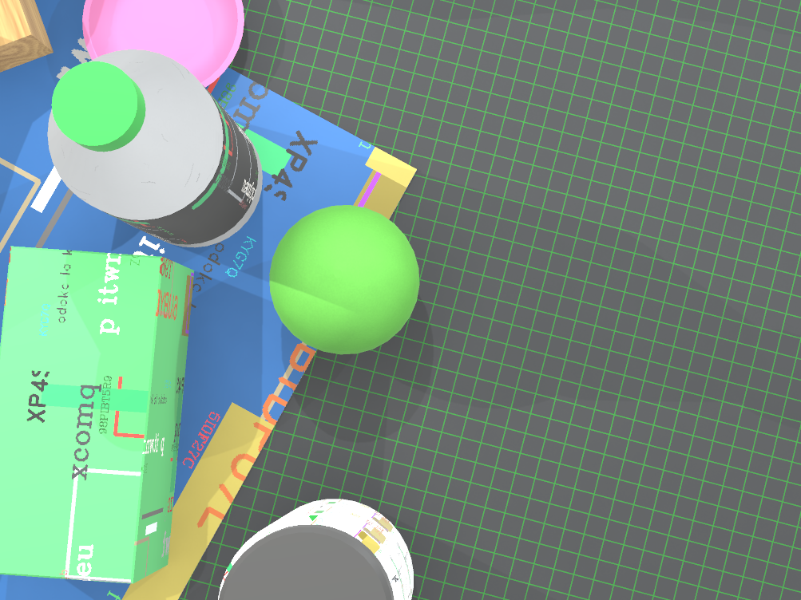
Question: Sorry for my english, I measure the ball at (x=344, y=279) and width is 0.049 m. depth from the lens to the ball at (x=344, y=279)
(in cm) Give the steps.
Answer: True size = 4.9 cm (from the question)
Opposite edges: (269, 279), (418, 279)
Size in pixels = 418 - 269 = 149 px
Focal length: about 1500 px
Distance = focal length * true size / size in pixels = 1500 * 4.9 / 149 = 49.3 cm
